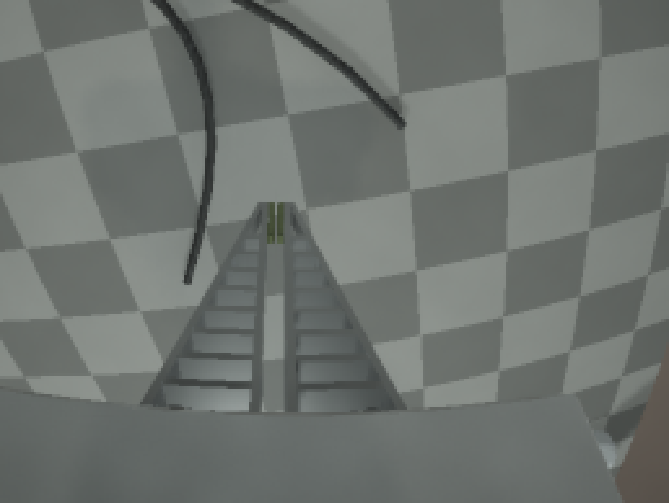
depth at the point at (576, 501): 82 millimeters
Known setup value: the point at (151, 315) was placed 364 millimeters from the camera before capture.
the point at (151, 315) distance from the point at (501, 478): 312 millimeters
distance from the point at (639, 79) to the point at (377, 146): 162 millimeters
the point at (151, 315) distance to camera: 364 millimeters
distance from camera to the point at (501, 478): 86 millimeters
